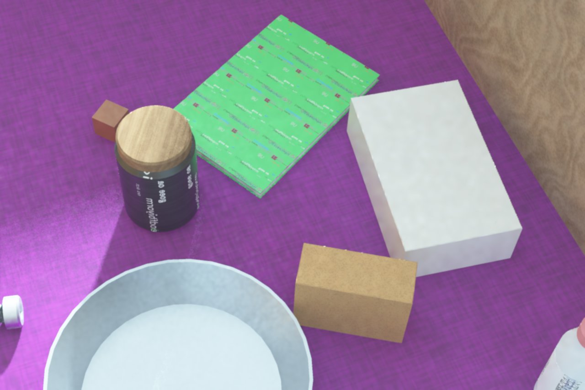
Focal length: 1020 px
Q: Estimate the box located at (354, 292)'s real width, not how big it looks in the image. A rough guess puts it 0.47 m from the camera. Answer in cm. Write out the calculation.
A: Distance: about 92.2 cm
Endpoints: (296, 283), (412, 303)
Size in the image = sqrt((412 - 296)^2 + (303 - 283)^2) = 118 px
Actual size = distance * size in the image / focal length = 92.2 * 118 / 1020 = 10.7 cm
